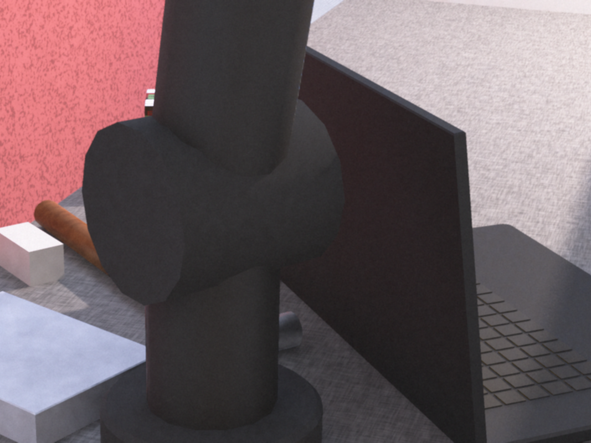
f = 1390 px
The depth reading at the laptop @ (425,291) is 89.5cm.
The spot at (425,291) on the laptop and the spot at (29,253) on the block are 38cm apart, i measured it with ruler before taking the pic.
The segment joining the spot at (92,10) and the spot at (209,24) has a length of 142.9cm.
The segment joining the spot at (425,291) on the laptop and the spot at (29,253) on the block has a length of 38cm.
